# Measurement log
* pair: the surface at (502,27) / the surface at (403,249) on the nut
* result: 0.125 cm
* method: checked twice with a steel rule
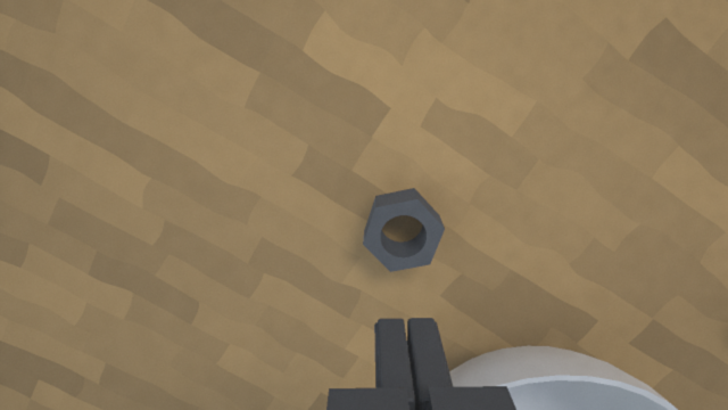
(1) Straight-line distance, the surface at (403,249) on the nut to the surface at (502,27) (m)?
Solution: 0.125 cm can't be right. It looks like about 0.125 m.
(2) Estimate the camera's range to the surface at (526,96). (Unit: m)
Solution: 0.205 m
